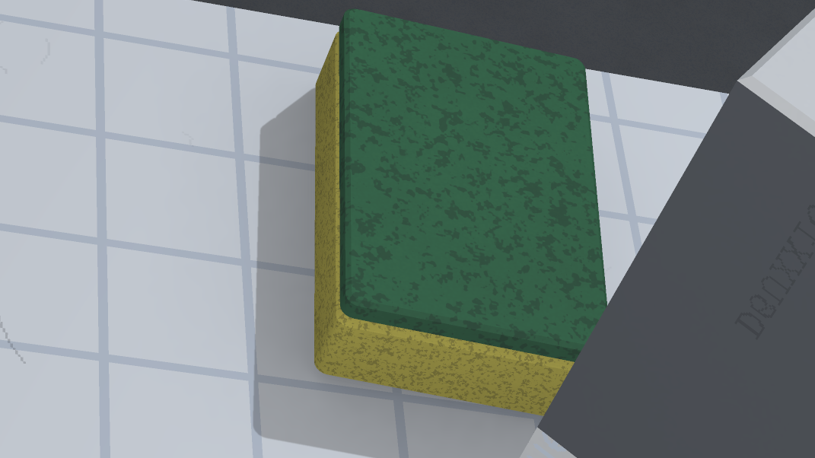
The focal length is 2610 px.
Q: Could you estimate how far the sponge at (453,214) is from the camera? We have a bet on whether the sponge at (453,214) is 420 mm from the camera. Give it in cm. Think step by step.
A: True size: about 6.3 cm
Edges: (315, 211), (598, 213)
Size in pixels = sqrt((598 - 315)^2 + (213 - 211)^2) = 283 px
Distance from the camera = focal length * true size / size in pixels = 2610 * 6.3 / 283 = 58.1 cm
